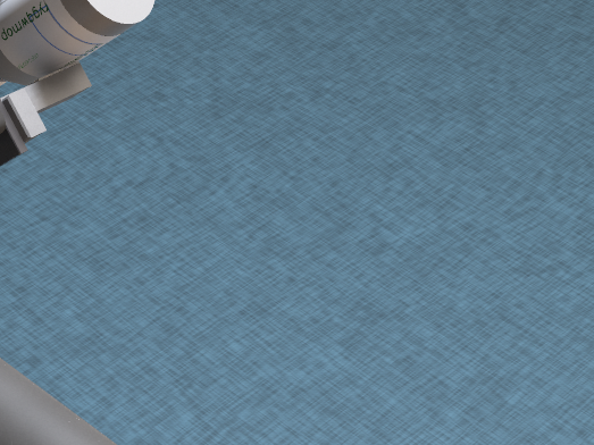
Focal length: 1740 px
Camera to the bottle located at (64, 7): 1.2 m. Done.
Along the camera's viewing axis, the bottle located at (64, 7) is 1.2 m out.
